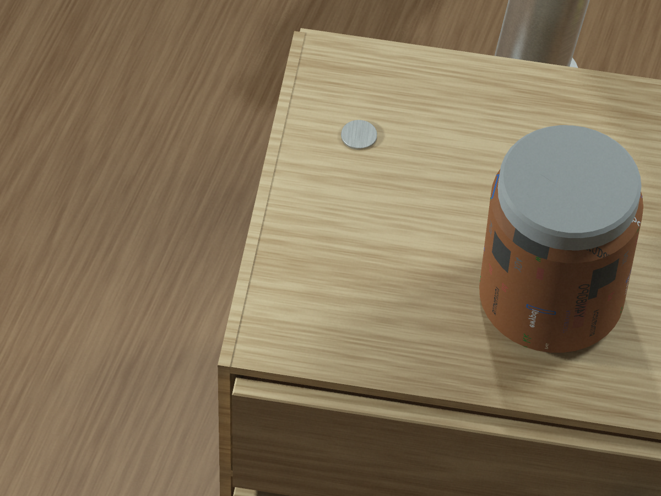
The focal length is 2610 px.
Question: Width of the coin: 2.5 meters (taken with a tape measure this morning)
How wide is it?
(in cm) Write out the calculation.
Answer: 2.5 meters can't be right, so I'll go by the picture.
Depth ≈ 155.4 cm
Opposite edges: (341, 135), (377, 135)
Size in pixels = 377 − 341 = 36 px
Real size = depth × size in pixels / focal length = 155.4 × 36 / 2610 = 2.1 cm
